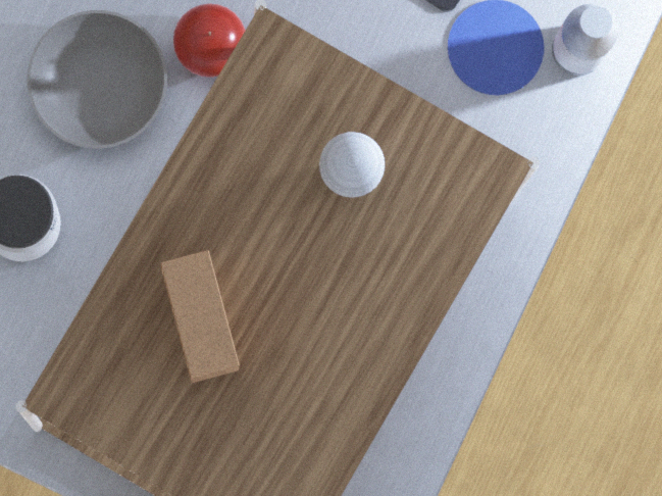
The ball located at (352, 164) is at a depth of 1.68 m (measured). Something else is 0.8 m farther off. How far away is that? 2.48 m
